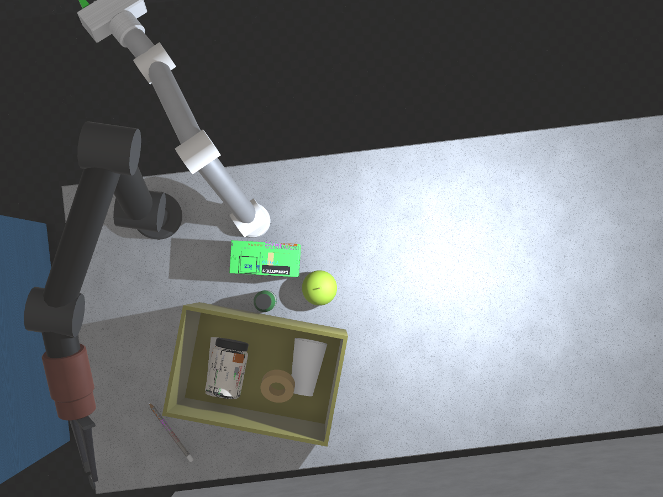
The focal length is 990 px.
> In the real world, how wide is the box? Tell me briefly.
The span of the box from edge to edge is 0.2 ft.
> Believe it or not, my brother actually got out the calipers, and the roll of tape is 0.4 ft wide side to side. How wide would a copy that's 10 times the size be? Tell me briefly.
That would be 4 ft.
